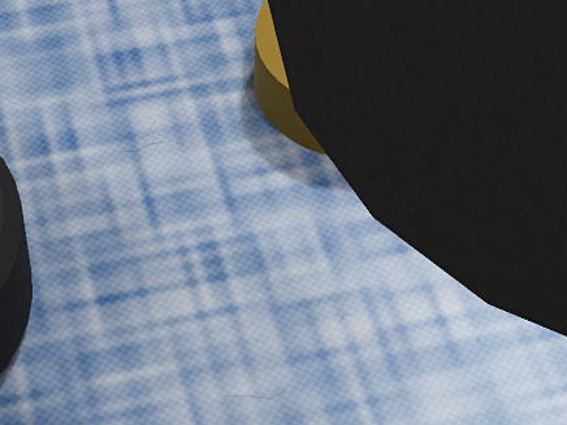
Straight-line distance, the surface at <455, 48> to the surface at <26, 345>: 28 cm.
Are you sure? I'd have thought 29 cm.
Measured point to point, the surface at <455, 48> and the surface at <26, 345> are 28 cm apart.
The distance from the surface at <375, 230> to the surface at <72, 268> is 8 cm.
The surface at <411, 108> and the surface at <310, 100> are 1 cm apart.
